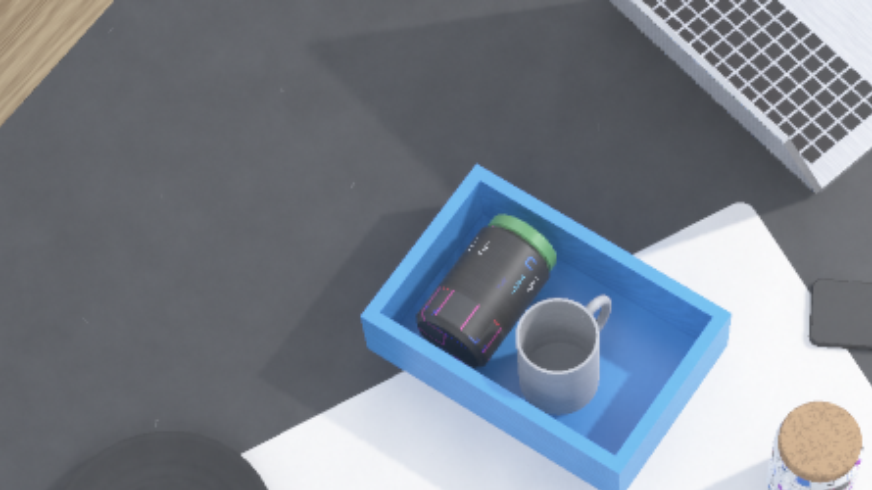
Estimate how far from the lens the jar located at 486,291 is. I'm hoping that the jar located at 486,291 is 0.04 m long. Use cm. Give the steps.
Actual size: about 14.8 cm
Edges: (443, 350), (533, 229)
Size in the image = sqrt((533 - 443)^2 + (350 - 229)^2) = 151 px
Focal length: about 2270 px
Distance = focal length * actual size / size in the image = 2270 * 14.8 / 151 = 222.5 cm
